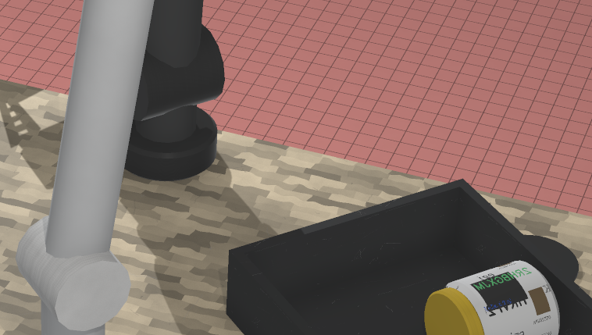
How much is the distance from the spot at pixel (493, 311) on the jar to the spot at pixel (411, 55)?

Somewhere around 2.15m.

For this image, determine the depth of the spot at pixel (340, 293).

It's about 2.13m away.

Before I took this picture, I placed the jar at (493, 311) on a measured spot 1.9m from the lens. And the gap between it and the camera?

The camera is 1.9m from the jar at (493, 311).

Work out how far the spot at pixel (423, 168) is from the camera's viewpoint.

3.64m from the camera.

